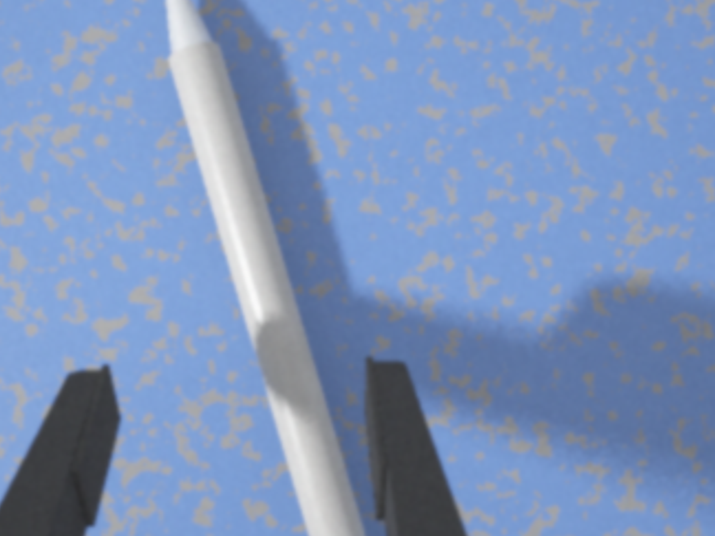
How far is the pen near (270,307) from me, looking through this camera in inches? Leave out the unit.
4.8
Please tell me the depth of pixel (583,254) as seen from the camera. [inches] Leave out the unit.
5.5
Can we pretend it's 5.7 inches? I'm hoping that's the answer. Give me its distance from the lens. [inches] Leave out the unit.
5.5
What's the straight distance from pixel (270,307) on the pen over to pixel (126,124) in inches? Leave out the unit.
1.6
